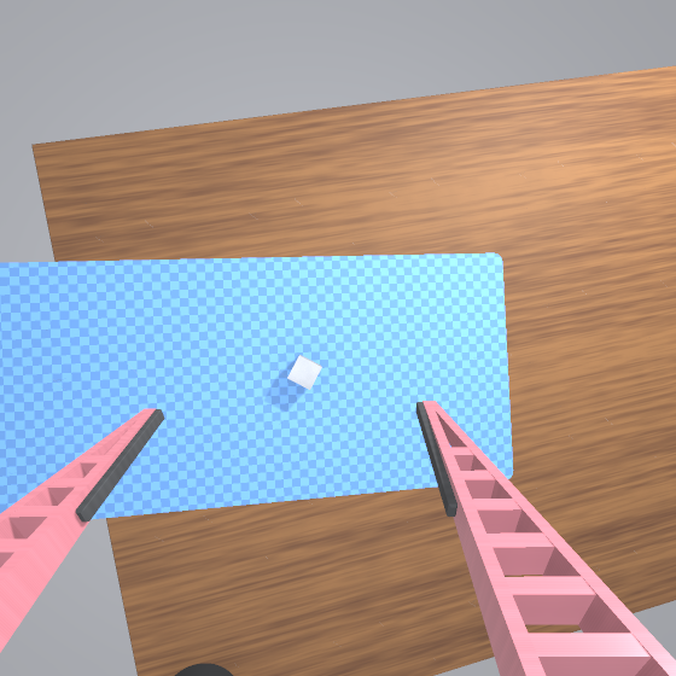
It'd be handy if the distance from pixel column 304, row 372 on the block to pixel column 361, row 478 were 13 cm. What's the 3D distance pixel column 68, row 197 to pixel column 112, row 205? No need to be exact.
5 cm.

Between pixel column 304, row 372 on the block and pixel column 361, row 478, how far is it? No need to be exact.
15 cm.

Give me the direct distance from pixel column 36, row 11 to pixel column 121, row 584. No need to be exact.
153 cm.

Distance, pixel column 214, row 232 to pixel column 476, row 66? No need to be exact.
124 cm.

